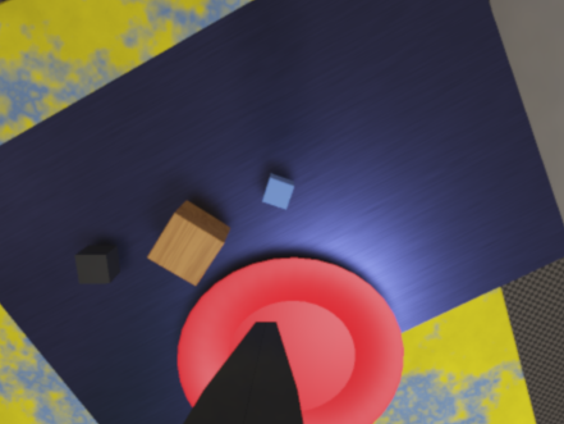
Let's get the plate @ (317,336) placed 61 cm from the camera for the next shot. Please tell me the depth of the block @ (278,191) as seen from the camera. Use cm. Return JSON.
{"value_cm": 40.6}
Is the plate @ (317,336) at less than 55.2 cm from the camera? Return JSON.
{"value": true}
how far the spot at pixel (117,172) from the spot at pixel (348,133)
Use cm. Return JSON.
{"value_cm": 21.6}
